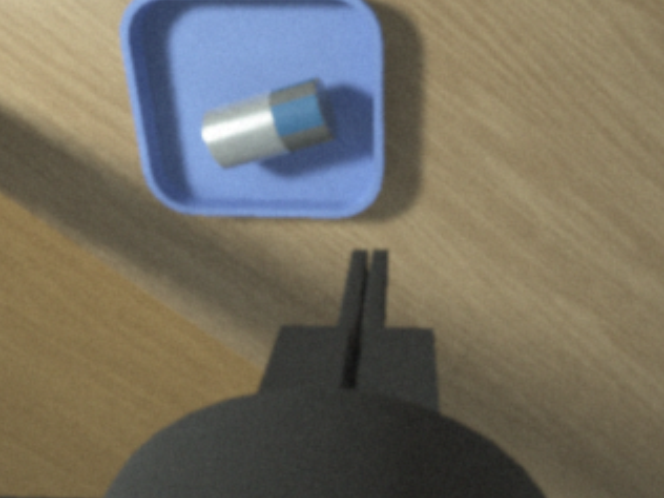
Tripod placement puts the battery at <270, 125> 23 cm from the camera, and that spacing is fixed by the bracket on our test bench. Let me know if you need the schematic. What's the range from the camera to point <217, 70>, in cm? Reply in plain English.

The camera is 25 cm from point <217, 70>.

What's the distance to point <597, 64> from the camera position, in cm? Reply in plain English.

It's 22.6 cm away.

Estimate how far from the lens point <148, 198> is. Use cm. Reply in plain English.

It's 28.9 cm away.

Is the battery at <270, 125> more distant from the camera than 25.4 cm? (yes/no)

no

